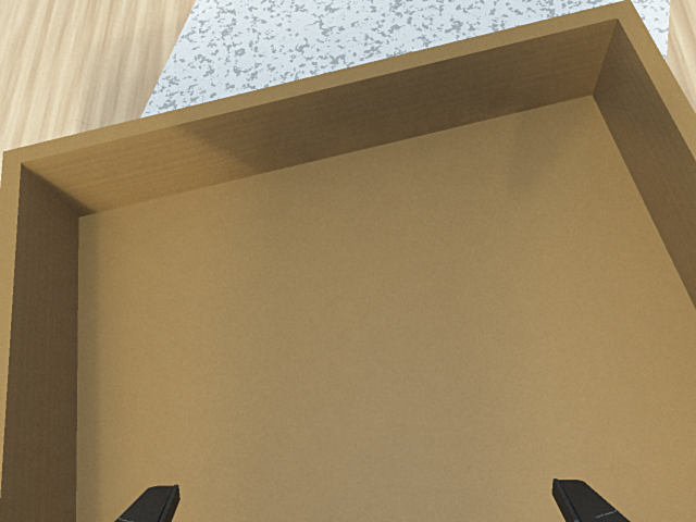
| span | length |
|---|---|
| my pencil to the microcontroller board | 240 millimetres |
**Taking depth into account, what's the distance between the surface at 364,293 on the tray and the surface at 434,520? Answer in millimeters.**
about 83 millimetres

